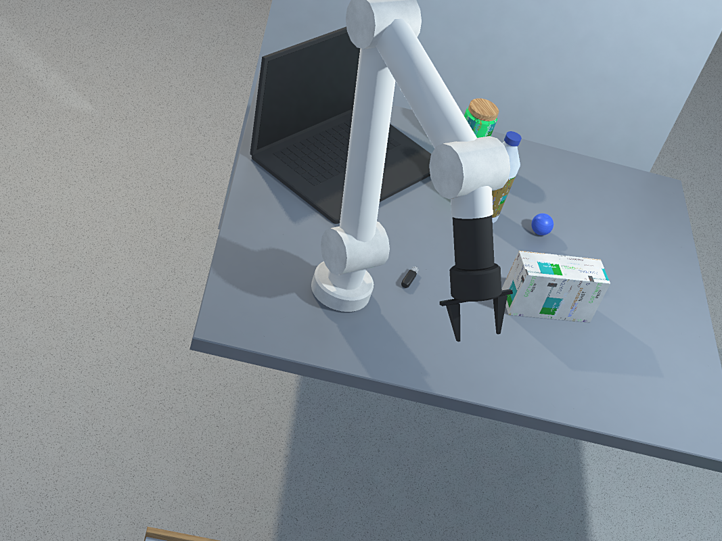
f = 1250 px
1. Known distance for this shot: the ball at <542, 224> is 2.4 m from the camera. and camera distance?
2.4 m, as you mentioned.
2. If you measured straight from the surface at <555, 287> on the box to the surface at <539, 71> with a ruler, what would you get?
I get 0.79 m.
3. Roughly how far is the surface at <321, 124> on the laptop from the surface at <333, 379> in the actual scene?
0.66 m
